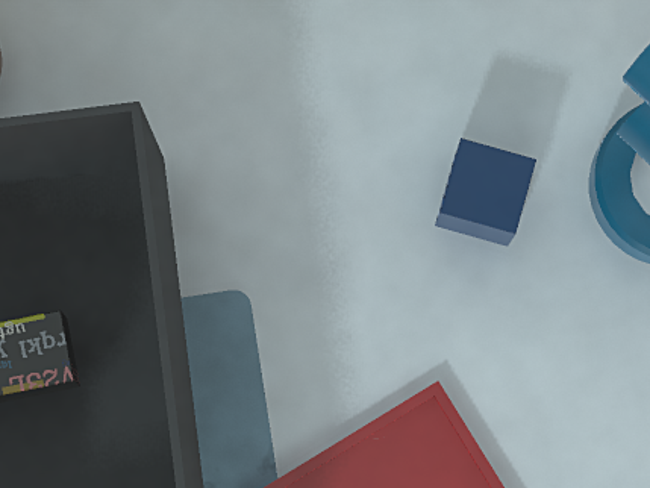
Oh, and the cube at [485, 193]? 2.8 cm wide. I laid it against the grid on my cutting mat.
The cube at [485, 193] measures 2.8 cm across.
